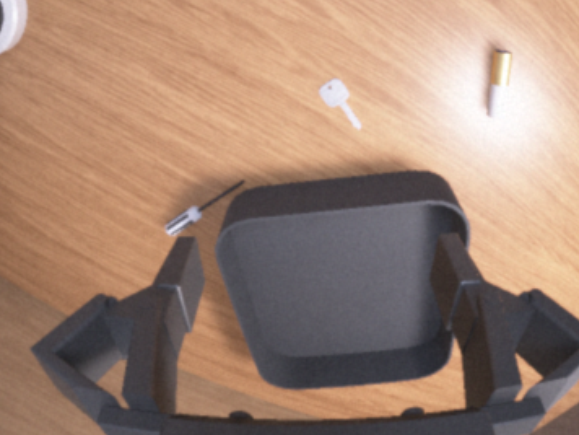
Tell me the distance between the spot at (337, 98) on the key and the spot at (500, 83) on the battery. 0.154 metres
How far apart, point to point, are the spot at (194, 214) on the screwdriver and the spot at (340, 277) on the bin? 0.188 metres
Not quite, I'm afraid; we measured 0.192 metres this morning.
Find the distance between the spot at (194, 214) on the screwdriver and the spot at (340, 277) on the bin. 0.192 metres
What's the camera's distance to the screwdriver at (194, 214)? 0.441 metres
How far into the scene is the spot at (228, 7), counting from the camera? 0.33 metres
